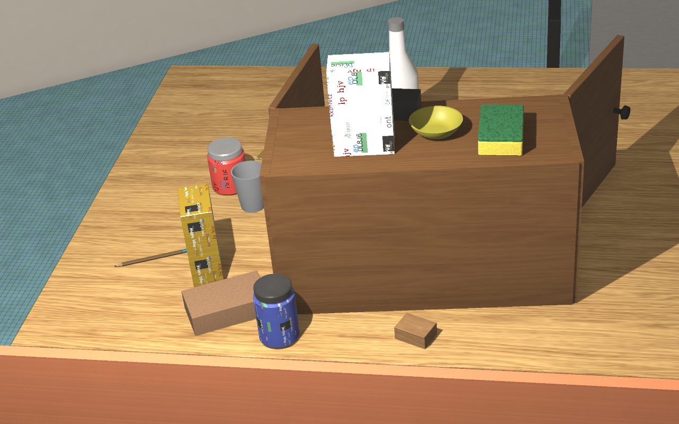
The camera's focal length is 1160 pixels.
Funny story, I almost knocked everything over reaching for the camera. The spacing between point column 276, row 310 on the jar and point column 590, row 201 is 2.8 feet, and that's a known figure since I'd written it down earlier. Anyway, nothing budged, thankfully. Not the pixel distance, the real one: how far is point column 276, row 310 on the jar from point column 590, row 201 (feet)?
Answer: 2.8
